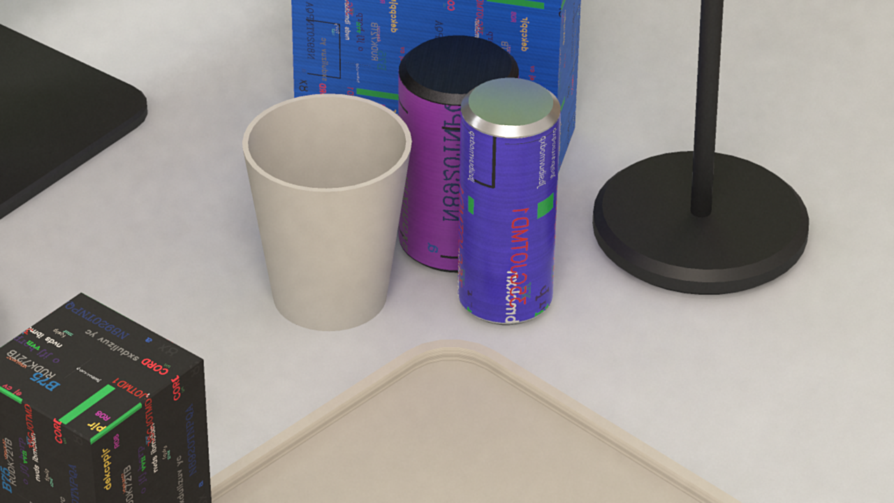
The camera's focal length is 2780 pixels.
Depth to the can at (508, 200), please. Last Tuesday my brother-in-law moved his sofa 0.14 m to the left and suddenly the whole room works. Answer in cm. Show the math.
Real span: about 5.2 cm
Edge pixels: (459, 200), (556, 202)
Apparent span = sqrt((556 - 459)^2 + (202 - 200)^2) = 97 px
Depth = focal length * real span / apparent span = 2780 * 5.2 / 97 = 149.0 cm
